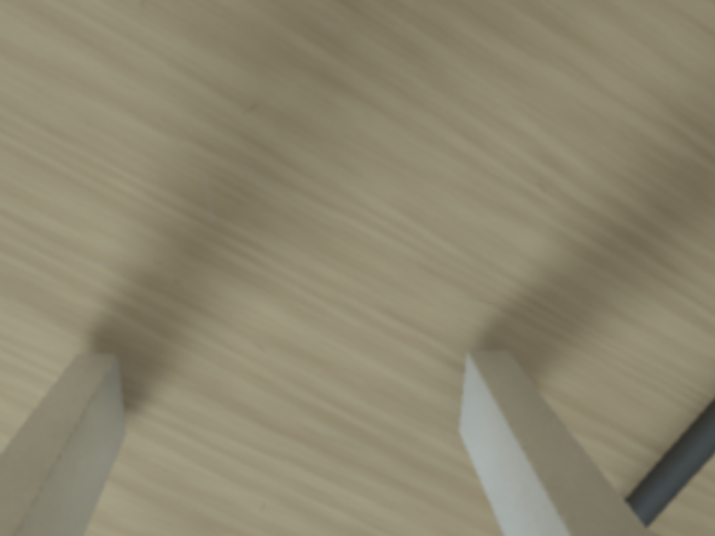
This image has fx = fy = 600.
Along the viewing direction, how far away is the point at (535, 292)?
roughly 12 centimetres
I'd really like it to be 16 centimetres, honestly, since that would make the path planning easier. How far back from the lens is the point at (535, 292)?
roughly 12 centimetres
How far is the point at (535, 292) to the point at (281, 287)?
roughly 5 centimetres
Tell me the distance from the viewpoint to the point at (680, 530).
roughly 15 centimetres
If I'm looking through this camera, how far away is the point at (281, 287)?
roughly 12 centimetres
